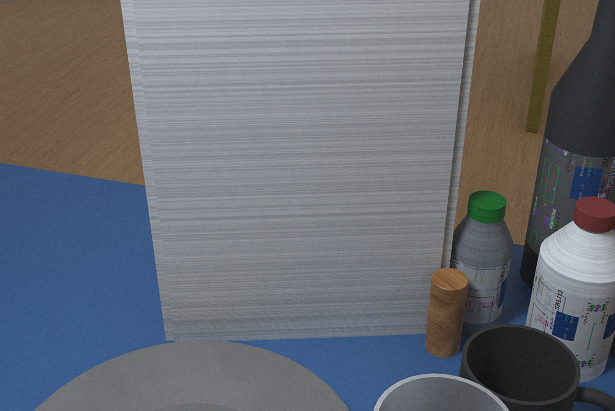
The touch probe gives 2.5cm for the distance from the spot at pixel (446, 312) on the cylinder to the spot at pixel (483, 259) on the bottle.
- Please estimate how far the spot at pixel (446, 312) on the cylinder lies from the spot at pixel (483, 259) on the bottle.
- 2.5cm.
